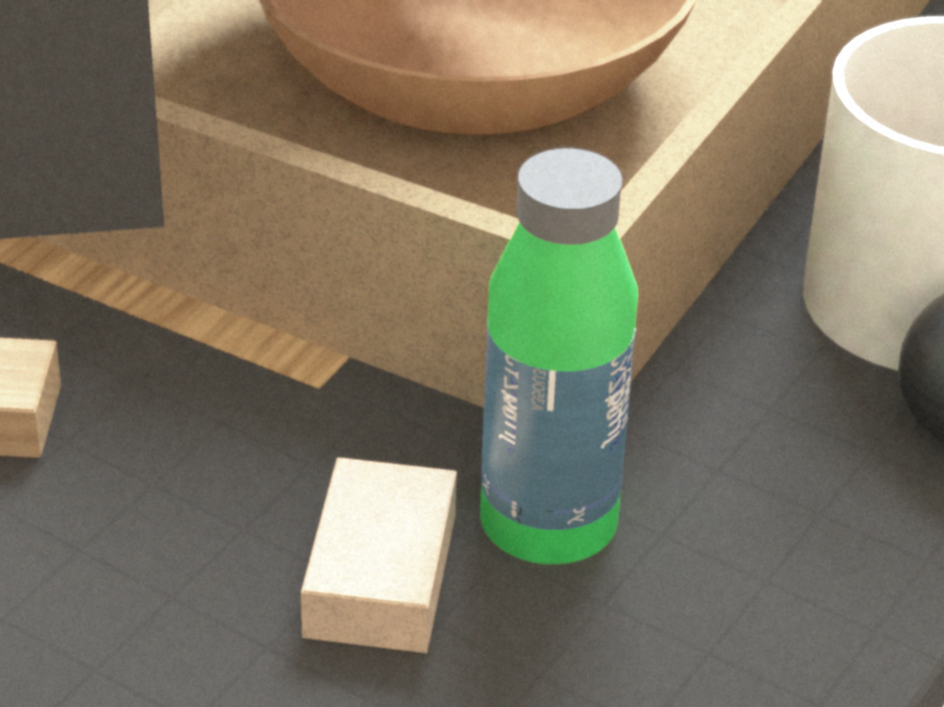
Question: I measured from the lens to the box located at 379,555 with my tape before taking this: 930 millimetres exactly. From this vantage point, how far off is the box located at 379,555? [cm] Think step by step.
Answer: Distance = 93.0 cm (your figure)
Answer: 93.0 cm
